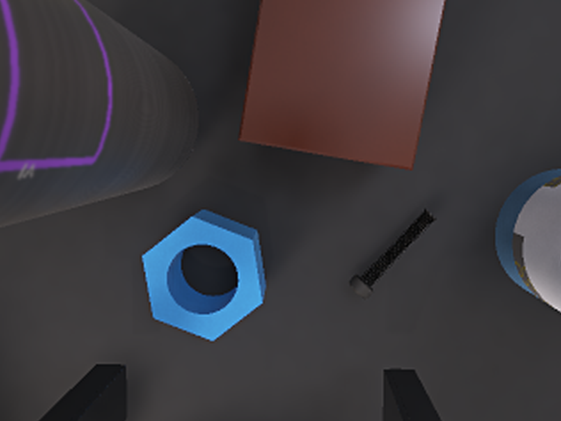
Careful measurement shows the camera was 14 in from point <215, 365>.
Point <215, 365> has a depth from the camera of 14 in.
